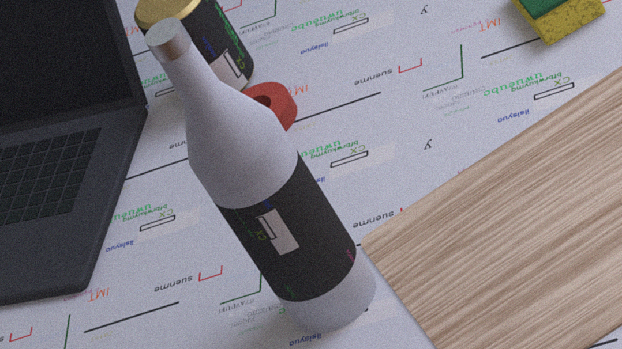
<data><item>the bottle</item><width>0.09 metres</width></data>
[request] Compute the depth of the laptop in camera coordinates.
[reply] 2.54 metres from the camera.
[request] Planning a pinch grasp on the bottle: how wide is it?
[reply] According to the information above, 0.09 metres.
